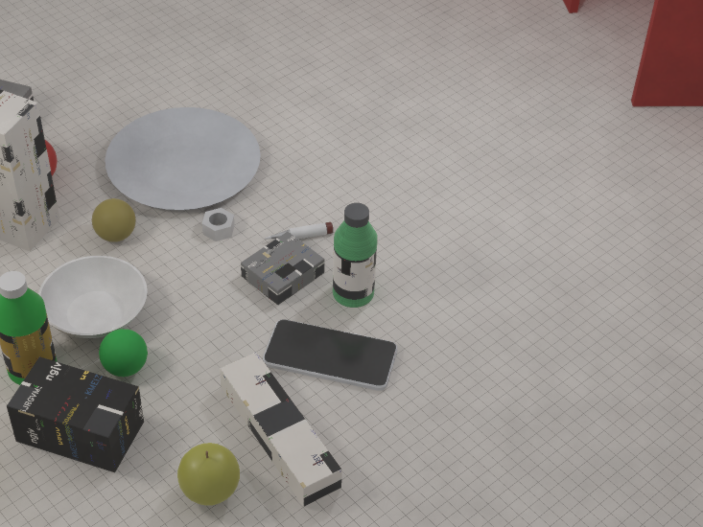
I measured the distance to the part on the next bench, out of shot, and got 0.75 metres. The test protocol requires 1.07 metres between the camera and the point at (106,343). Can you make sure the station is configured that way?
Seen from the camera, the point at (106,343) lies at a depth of 1.49 metres.
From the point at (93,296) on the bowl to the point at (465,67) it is 0.7 metres.
